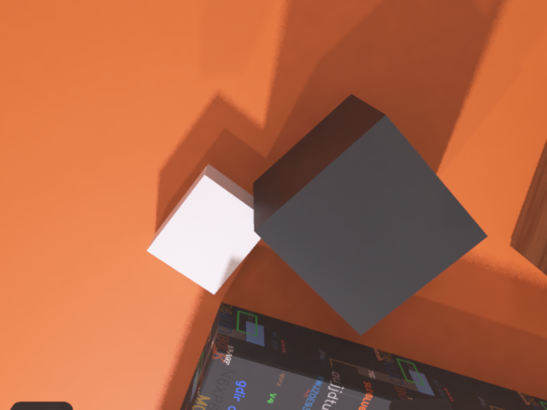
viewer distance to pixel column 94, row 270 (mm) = 184
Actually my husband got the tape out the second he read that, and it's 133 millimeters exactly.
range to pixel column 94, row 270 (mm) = 133
